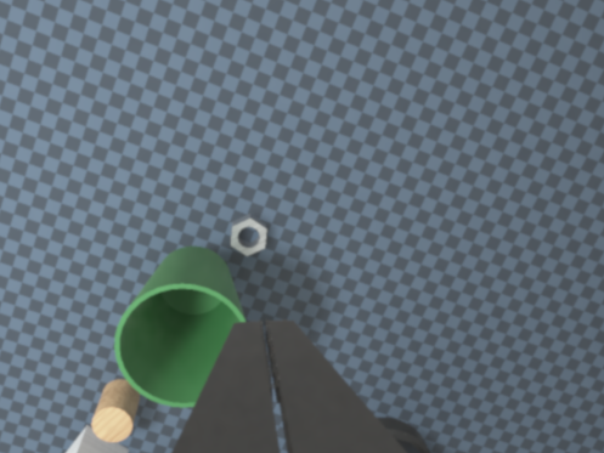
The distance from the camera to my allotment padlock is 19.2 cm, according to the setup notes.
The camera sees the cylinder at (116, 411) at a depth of 46.6 cm.
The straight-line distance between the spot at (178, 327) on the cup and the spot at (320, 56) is 22.5 cm.
